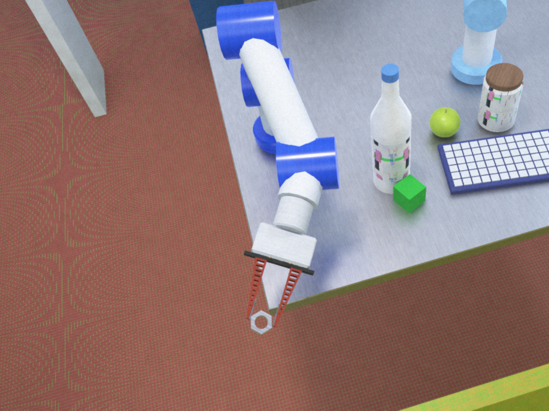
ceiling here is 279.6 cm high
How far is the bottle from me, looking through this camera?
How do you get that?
Physical size ≈ 7.2 cm
Edge pixels: (371, 128), (410, 128)
Apparent size = 410 − 371 = 39 px
Focal length ≈ 580 px
Distance = focal length × physical size / apparent size = 580 × 7.2 / 39 = 107.1 cm
